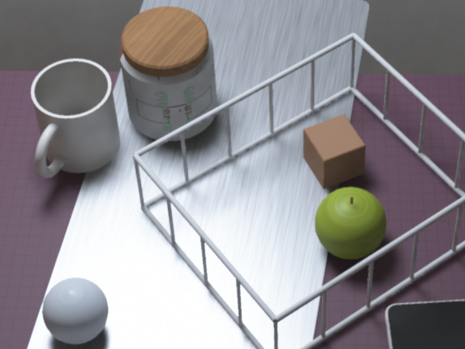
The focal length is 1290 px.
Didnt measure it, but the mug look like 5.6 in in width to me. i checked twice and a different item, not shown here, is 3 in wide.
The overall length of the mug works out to 4.3 in.
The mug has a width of 2.8 in.
